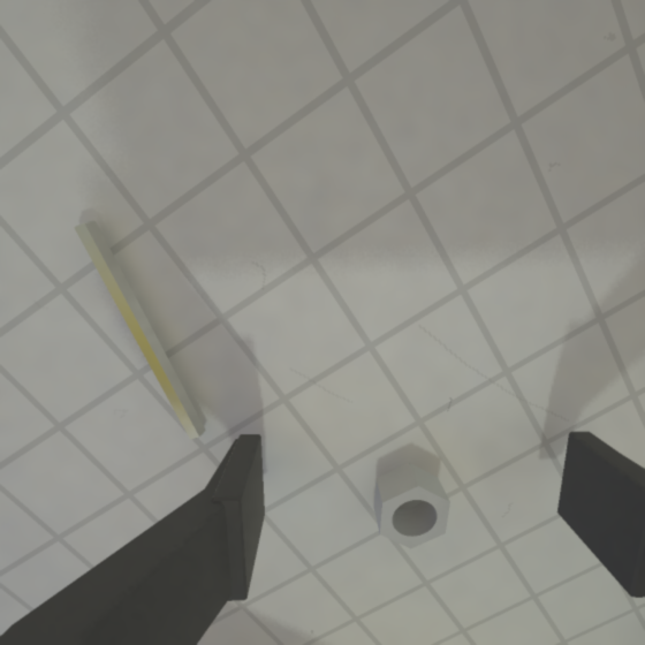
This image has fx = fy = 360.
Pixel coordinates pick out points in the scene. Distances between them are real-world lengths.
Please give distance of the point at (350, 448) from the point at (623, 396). 0.082 m
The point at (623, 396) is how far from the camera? 0.106 m
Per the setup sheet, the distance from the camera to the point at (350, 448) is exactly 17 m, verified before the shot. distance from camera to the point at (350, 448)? 17 m can't be right. It looks like about 0.108 m.
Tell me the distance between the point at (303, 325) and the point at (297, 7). 0.07 m
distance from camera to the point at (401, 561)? 0.121 m
